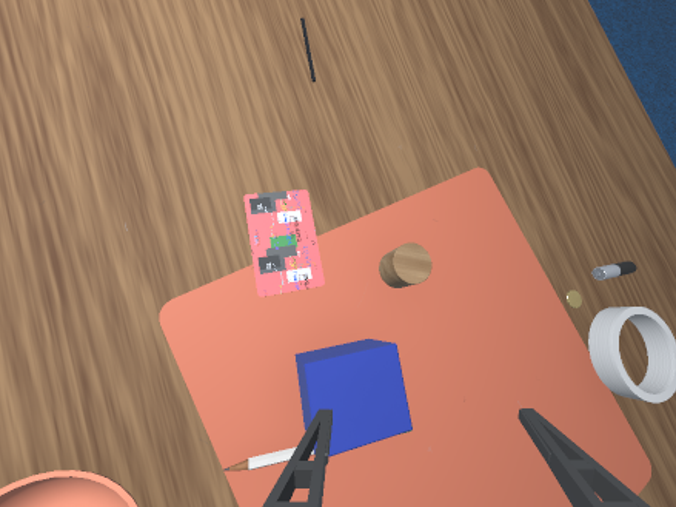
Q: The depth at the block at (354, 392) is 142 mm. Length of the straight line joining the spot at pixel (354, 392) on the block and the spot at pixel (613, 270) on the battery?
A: approx. 241 mm
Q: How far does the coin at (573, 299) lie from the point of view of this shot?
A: approx. 235 mm
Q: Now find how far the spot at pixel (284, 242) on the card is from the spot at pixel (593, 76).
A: approx. 362 mm
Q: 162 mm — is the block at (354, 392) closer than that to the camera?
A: yes
